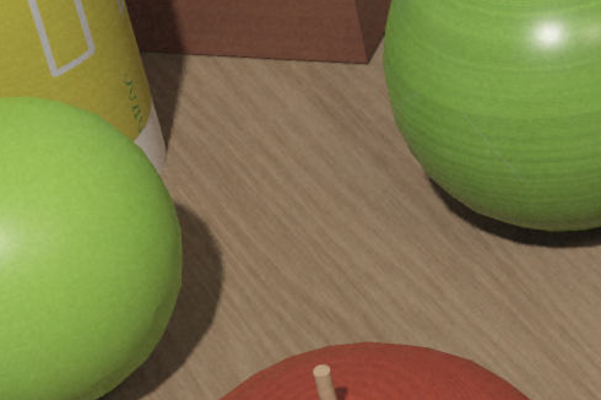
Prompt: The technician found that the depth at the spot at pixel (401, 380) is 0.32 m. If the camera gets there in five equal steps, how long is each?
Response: 0.064 m

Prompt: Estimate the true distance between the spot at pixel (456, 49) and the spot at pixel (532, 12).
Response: 0.017 m

